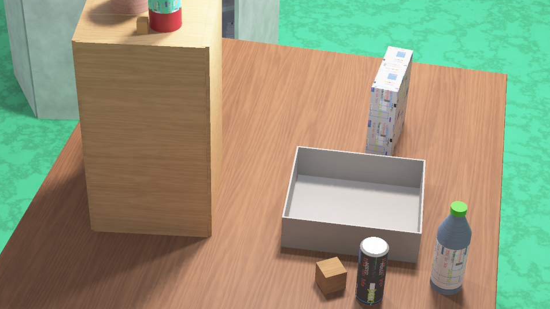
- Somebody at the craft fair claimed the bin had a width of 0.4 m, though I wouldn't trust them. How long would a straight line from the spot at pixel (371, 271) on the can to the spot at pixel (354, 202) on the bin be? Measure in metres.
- About 0.31 m
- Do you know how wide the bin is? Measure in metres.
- About 0.29 m
